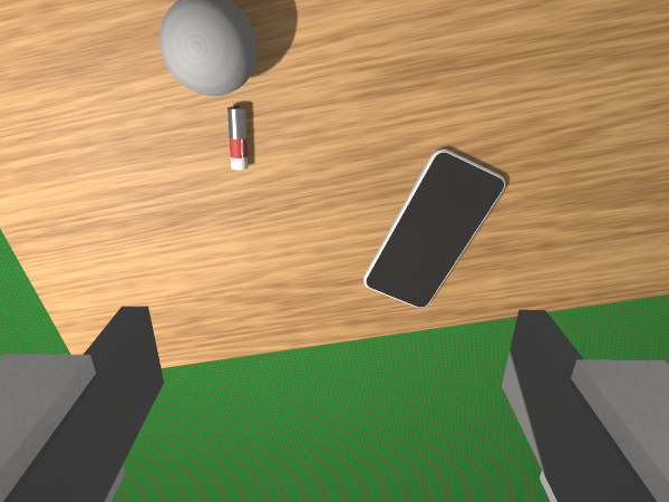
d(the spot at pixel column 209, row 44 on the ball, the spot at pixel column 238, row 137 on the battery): 8.7 cm
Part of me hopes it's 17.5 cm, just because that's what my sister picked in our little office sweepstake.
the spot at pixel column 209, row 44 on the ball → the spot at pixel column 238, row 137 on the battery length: 8.7 cm
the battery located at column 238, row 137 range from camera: 35.1 cm
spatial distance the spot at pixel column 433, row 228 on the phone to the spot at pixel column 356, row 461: 146.2 cm
